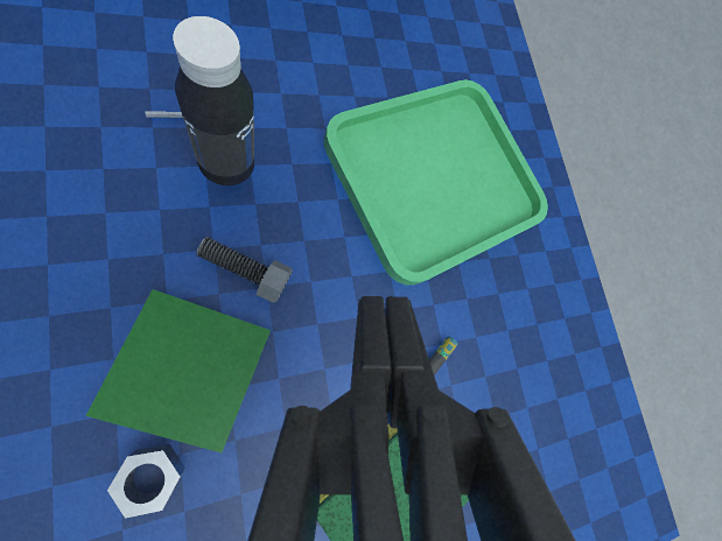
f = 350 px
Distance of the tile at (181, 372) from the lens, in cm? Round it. 23 cm from the camera.
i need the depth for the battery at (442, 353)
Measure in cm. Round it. Looks like 28 cm.
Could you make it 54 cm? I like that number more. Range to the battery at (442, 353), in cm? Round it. 28 cm or so.
